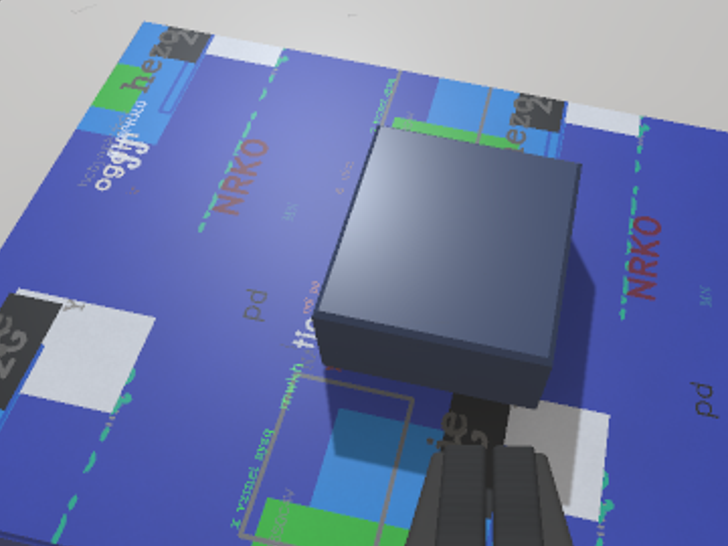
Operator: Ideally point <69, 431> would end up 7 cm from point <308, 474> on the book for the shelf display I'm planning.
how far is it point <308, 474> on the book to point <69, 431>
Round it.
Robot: 5 cm
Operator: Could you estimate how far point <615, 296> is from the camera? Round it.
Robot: 18 cm
